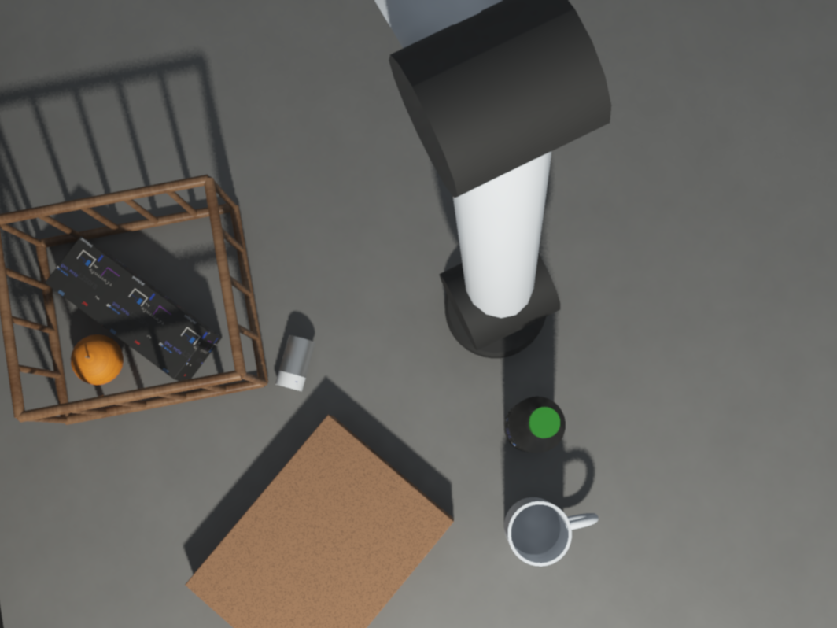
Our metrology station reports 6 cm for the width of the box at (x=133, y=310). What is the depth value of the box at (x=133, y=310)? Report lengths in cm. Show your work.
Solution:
Actual size: about 6.0 cm (given)
Edge pixels: (114, 335), (151, 285)
Size in the image = sqrt((151 - 114)^2 + (335 - 285)^2) = 62 px
Focal length: about 1040 px
Distance = focal length * actual size / size in the image = 1040 * 6.0 / 62 = 100.6 cm
